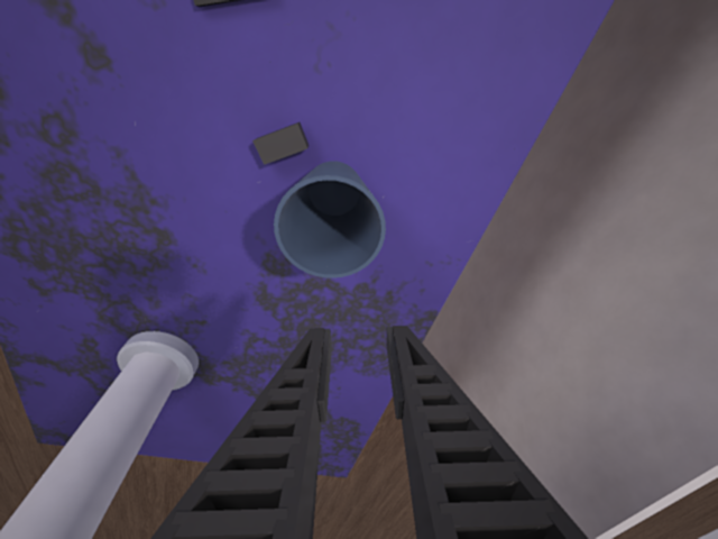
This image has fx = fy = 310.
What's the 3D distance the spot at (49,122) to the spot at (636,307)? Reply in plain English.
Roughly 640 millimeters in a straight line.
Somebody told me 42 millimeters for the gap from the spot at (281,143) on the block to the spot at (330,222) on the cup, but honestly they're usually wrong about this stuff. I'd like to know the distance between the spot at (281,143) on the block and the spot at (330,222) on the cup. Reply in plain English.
My estimate is 82 millimeters.
